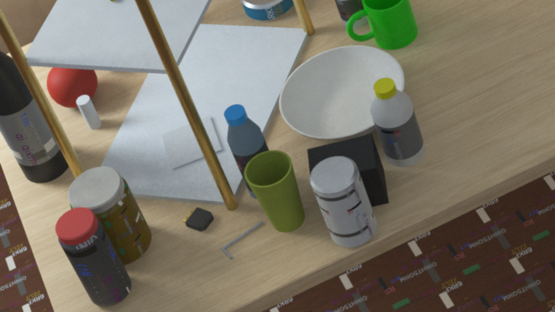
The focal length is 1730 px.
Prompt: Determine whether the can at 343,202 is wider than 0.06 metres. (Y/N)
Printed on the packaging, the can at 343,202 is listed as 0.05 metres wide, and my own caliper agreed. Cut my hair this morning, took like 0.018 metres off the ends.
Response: N

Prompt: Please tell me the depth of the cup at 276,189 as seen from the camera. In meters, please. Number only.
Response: 1.8

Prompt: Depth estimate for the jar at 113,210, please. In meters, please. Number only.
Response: 1.83

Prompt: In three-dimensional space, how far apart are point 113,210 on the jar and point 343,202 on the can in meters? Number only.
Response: 0.25

